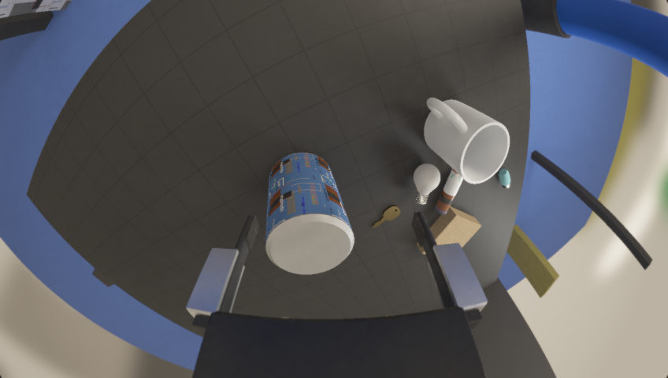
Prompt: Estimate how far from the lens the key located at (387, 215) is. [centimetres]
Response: 33.4 centimetres

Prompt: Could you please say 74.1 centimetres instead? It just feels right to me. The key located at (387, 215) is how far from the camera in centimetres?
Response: 33.4 centimetres

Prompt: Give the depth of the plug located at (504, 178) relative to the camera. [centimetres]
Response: 32.5 centimetres

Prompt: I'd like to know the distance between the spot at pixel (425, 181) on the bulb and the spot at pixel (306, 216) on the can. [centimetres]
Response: 17 centimetres

